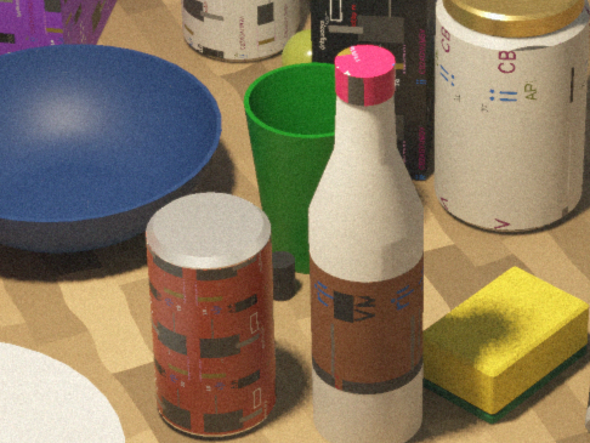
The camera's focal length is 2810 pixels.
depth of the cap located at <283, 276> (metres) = 1.6
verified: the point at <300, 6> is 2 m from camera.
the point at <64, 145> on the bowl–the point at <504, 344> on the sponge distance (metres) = 0.4
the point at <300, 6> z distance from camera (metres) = 2
